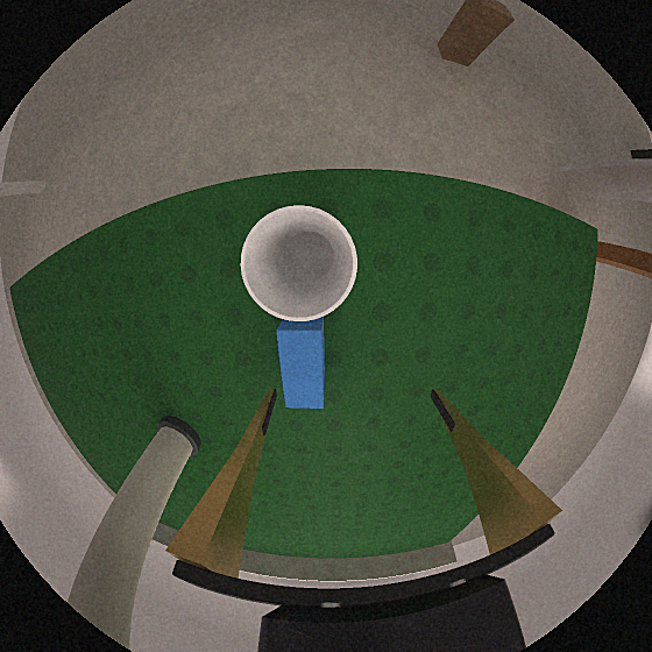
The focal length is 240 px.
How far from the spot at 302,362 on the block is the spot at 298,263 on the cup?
0.101 m.

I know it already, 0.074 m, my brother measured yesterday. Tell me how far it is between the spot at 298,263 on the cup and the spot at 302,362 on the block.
0.074 m.

